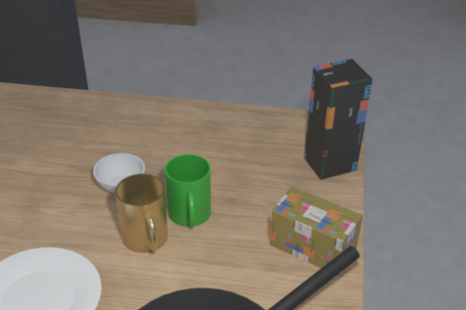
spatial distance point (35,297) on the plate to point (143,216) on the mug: 203mm
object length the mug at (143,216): 128mm
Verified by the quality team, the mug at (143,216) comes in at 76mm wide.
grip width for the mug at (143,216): 76mm
